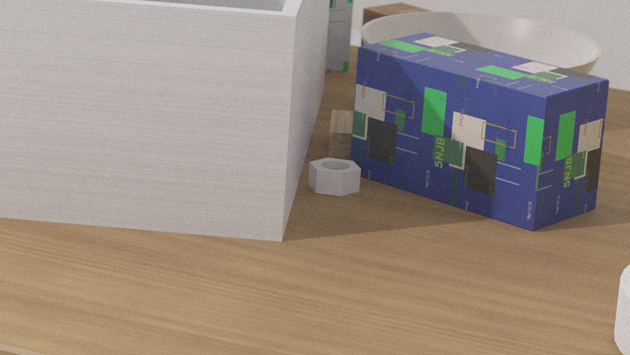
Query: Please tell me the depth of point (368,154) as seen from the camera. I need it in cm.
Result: ~118.2 cm
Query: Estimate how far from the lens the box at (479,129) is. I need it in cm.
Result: ~112.5 cm
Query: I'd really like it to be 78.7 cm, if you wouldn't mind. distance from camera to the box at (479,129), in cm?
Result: ~112.5 cm
